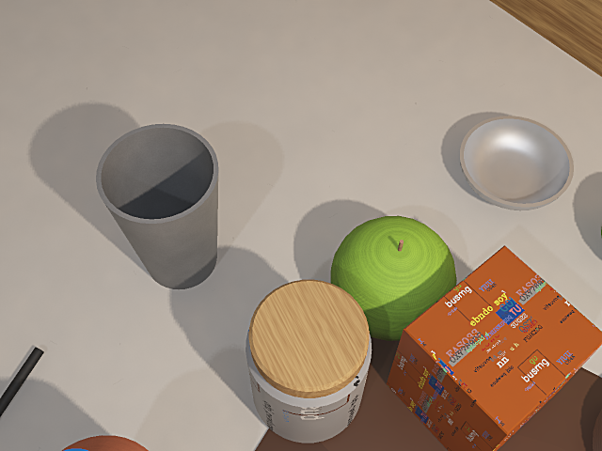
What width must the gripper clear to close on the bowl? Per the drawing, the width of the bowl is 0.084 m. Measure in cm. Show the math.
Real size = 8.4 cm (your figure)
So the width is 8.4 cm.
